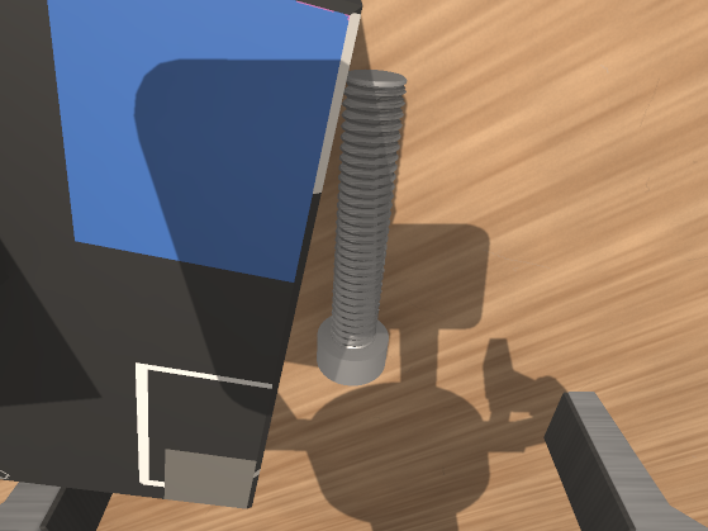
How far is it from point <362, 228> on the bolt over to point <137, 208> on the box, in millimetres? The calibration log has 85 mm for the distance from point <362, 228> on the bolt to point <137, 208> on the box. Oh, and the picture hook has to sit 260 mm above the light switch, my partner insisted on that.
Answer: 85 mm
